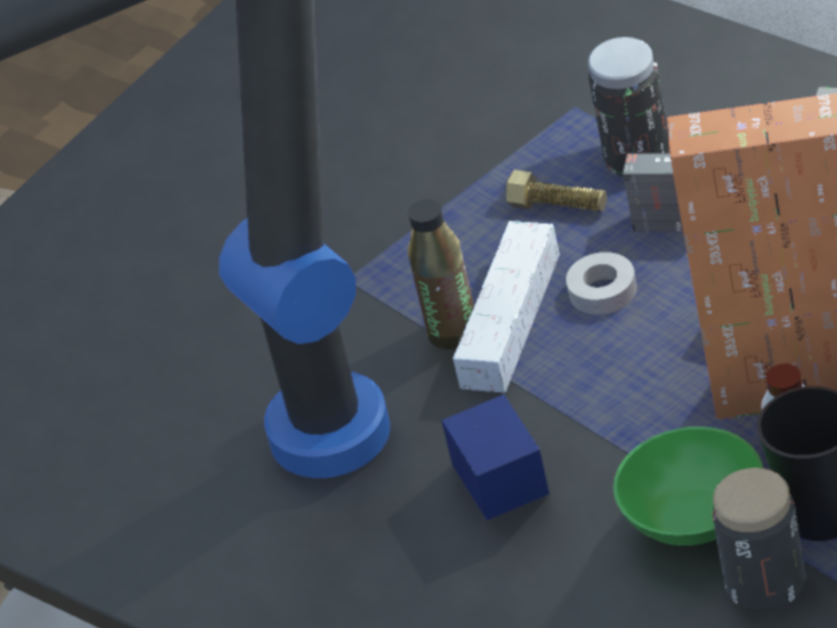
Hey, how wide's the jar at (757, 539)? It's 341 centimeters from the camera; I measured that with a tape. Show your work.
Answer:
Depth = 341.0 cm (given)
Edge pixels: (719, 545), (797, 532)
Size in the image = √((797 − 719)² + (545 − 532)²) = 79 px
Focal length ≈ 4120 px
True size = depth × size in the image ÷ focal length = 341.0 × 79 ÷ 4120 = 6.5 cm
